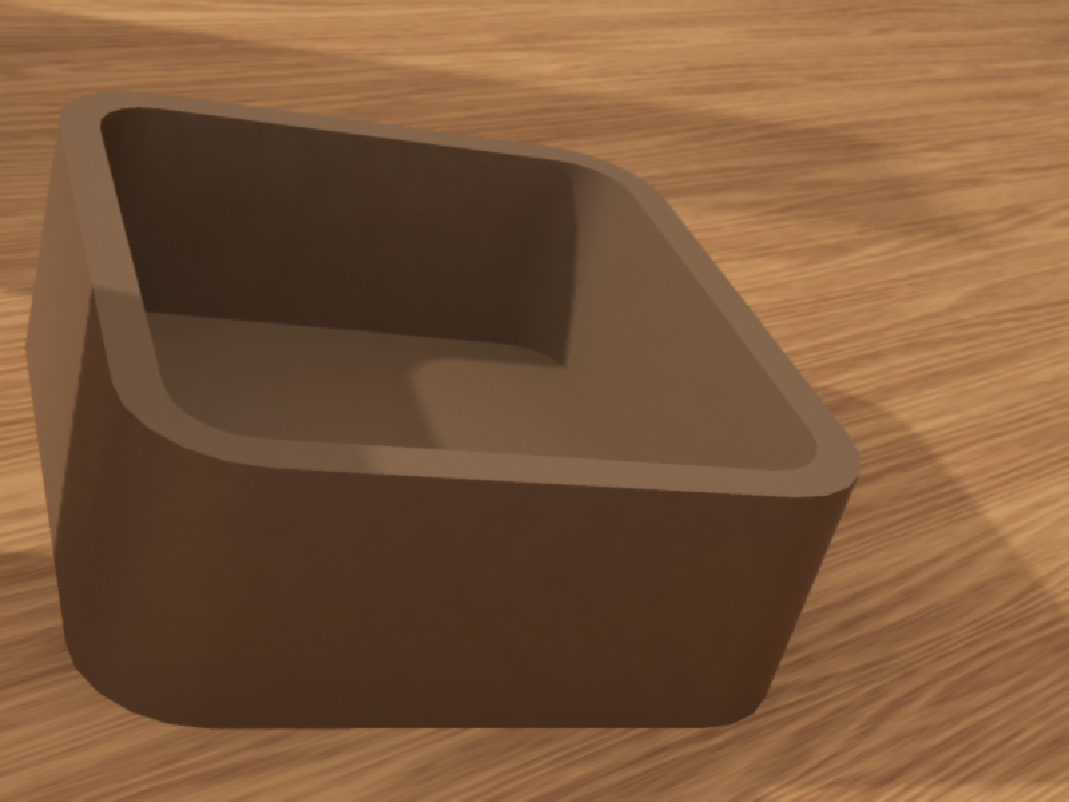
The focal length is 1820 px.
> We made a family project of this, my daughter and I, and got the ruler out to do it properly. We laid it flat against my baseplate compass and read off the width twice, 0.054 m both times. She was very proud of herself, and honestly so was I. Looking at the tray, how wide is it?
about 0.146 m
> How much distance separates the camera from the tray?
about 0.382 m
